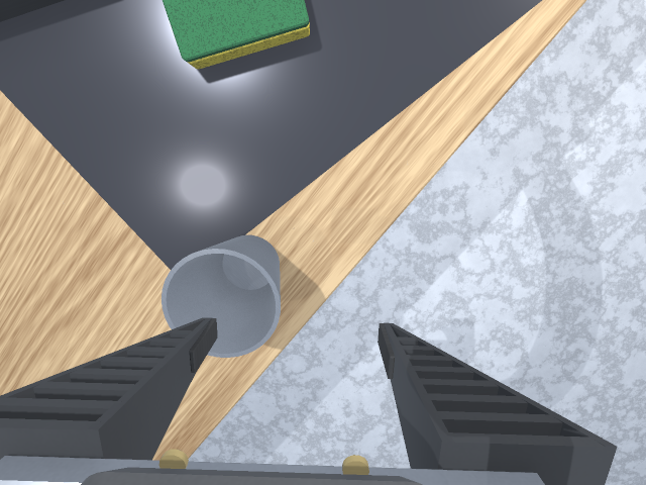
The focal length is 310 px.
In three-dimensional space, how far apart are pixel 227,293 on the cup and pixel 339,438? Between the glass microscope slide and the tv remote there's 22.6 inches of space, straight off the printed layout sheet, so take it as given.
The segment joining pixel 227,293 on the cup and pixel 339,438 has a length of 51.7 inches.

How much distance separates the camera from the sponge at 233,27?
In camera coordinates, the sponge at 233,27 has a depth of 8.2 inches.

